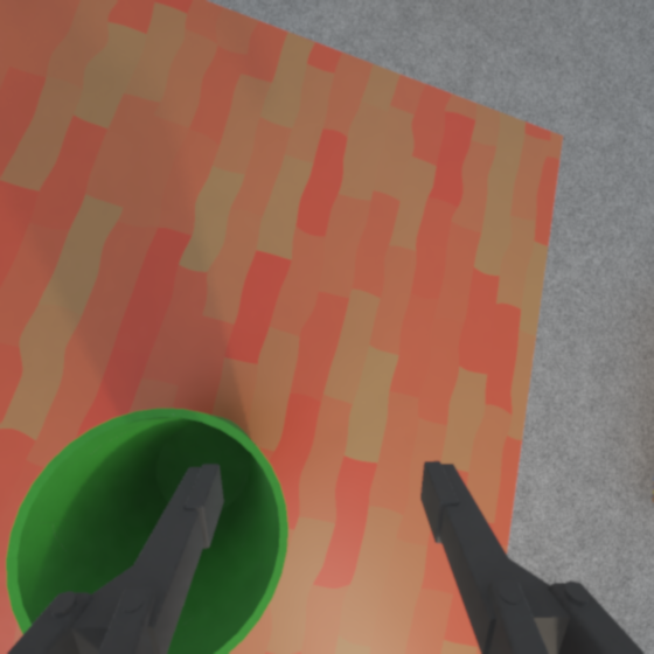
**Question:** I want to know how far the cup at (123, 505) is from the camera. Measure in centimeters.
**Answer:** 17.3 centimetres.

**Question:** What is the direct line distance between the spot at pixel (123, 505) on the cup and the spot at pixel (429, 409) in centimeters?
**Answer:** 18.7 centimetres.

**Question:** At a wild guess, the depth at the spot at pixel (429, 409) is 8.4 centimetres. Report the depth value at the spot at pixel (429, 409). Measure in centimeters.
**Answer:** 25.1 centimetres.

